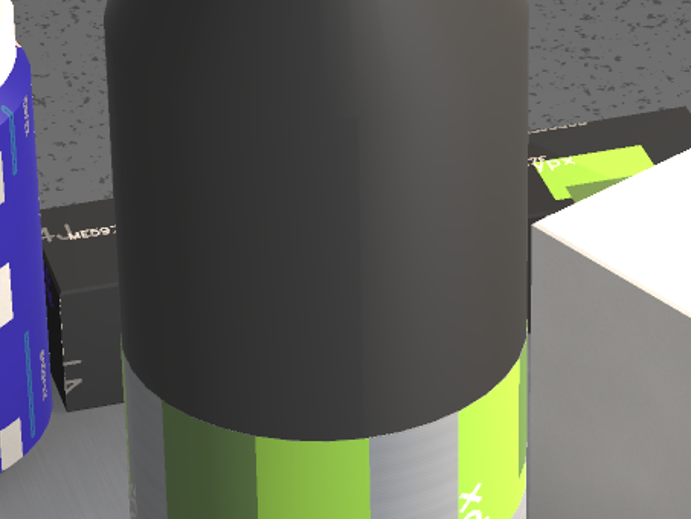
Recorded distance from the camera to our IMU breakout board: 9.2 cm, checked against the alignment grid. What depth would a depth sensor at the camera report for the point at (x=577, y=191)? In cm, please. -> 121.8 cm
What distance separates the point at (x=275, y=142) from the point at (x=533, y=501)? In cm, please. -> 28.2 cm
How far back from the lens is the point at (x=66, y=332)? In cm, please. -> 118.6 cm
